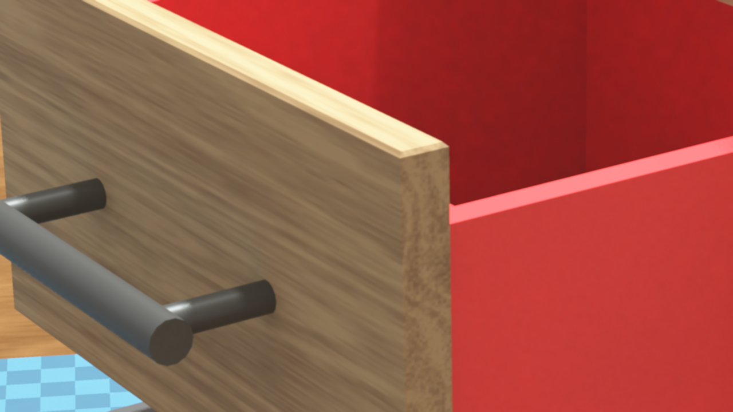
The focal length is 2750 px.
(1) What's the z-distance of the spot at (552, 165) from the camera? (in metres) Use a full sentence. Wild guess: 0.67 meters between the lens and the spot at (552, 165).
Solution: The range from the camera to the spot at (552, 165) is 0.819 meters.
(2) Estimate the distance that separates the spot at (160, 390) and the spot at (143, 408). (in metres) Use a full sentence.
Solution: The segment joining the spot at (160, 390) and the spot at (143, 408) has a length of 0.095 meters.
